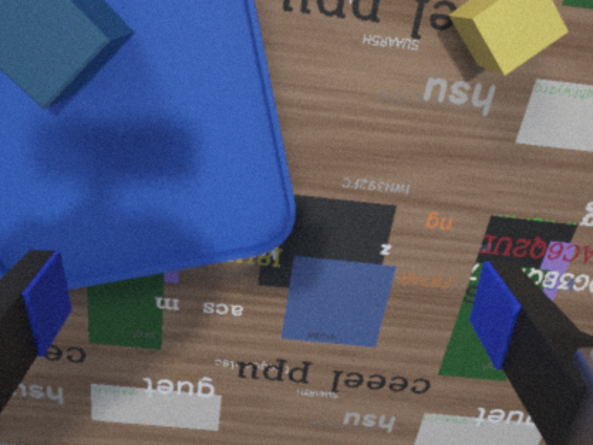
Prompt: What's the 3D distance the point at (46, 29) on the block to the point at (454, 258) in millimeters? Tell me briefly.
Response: Just about 252 mm.

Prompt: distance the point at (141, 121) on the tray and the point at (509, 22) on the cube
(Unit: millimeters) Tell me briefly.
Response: I get 184 mm.

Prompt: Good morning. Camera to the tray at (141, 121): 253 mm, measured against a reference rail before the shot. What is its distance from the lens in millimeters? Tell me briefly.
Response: The camera is 253 mm from the tray at (141, 121).

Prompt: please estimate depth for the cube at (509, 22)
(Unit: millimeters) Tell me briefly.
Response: The camera is 216 mm from the cube at (509, 22).

